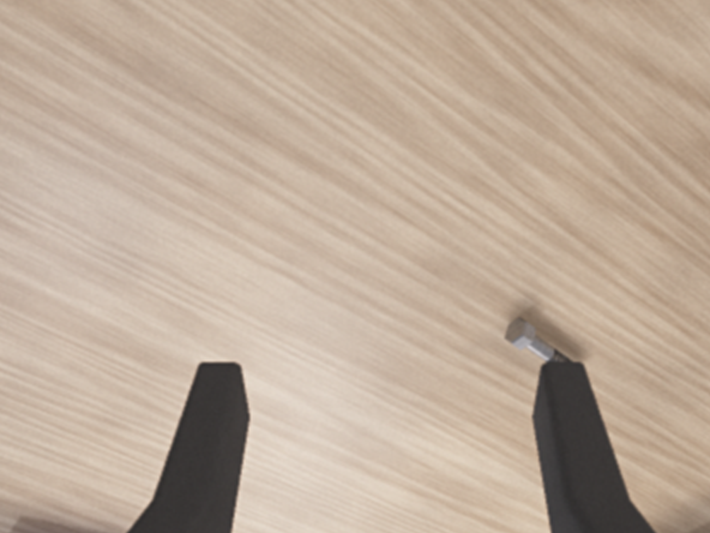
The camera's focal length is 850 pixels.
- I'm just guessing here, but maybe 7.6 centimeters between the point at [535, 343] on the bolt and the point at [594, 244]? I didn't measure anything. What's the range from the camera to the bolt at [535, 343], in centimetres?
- 19.7 centimeters
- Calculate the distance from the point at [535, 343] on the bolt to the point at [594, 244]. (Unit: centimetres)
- 2.9 centimeters
